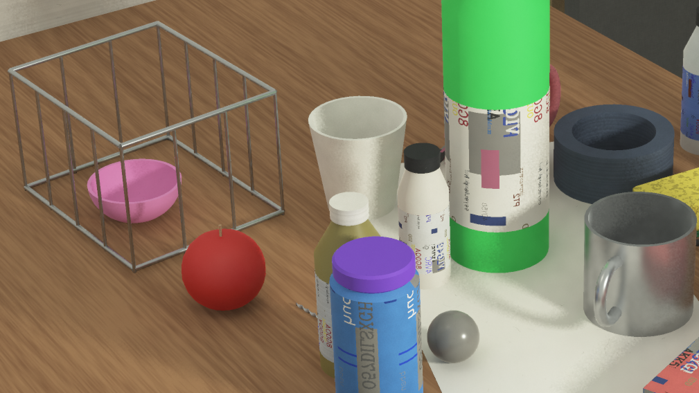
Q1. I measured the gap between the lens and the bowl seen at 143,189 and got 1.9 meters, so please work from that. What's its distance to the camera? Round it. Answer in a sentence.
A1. The stated value is 1.9 meters.

